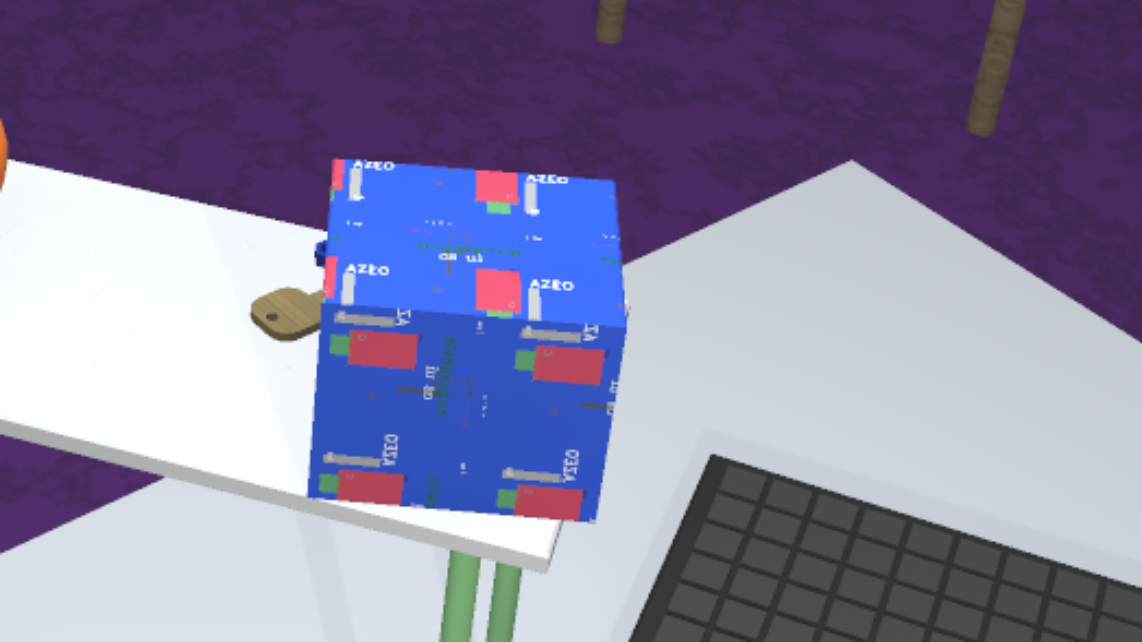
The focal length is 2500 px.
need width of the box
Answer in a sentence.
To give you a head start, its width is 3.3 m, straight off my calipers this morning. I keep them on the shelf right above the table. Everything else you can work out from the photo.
I think there's been a mix-up: it looks like 3.3 in, not 3.3 m.
